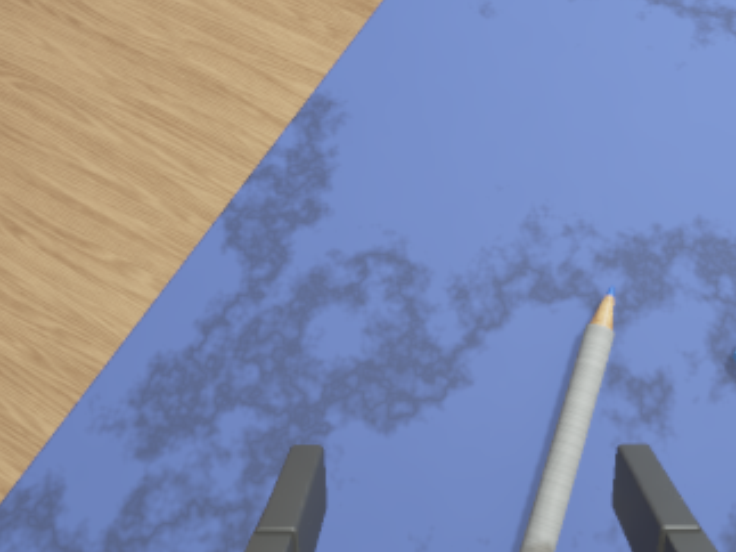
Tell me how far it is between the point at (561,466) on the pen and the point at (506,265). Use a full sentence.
The distance from the point at (561,466) on the pen to the point at (506,265) is 79 mm.
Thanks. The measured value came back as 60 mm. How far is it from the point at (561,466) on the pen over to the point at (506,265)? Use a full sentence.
The straight-line distance between the point at (561,466) on the pen and the point at (506,265) is 60 mm.
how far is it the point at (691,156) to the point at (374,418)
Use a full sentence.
The Euclidean distance from the point at (691,156) to the point at (374,418) measures 130 mm.
